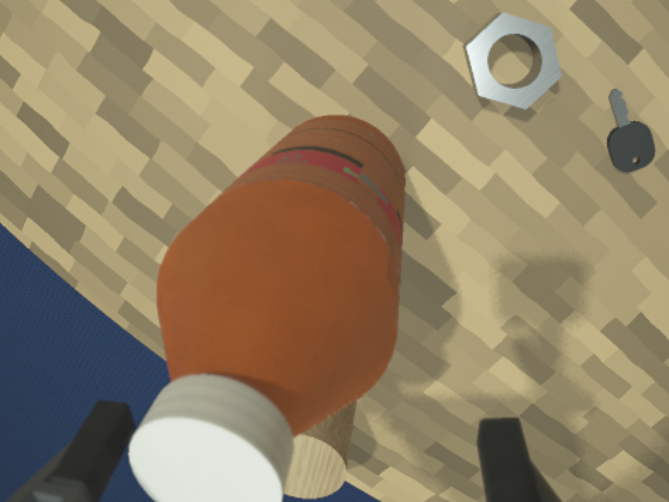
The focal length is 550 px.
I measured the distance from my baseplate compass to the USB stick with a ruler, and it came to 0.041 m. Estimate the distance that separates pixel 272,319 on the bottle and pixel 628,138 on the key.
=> 0.211 m.
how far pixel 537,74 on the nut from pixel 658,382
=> 0.209 m.
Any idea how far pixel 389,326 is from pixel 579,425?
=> 0.24 m.
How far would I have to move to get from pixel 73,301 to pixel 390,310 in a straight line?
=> 1.141 m.
